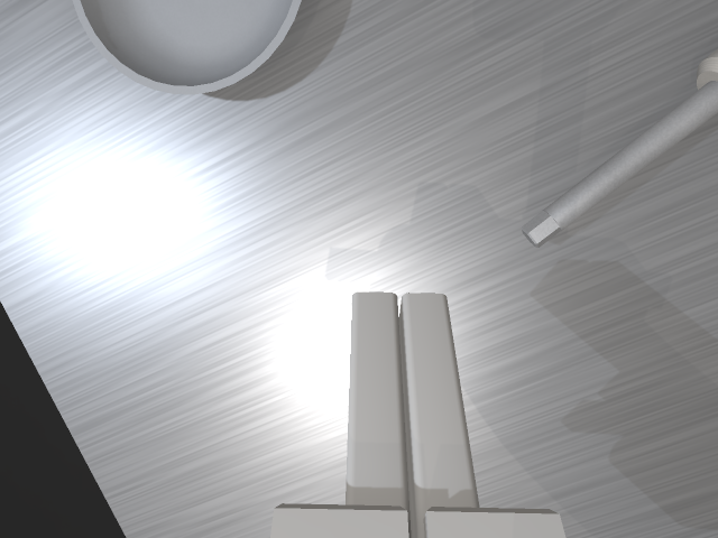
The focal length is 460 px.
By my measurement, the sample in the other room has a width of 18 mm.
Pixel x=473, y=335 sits 189 mm from the camera.
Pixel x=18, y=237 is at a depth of 208 mm.
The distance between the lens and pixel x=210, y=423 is 209 mm.
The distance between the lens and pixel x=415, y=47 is 177 mm.
